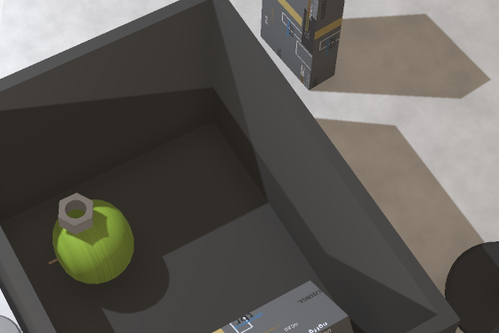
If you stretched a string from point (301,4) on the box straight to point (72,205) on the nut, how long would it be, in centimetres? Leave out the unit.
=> 31.9
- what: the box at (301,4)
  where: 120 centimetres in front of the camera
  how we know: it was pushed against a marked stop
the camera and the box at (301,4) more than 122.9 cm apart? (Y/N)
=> N
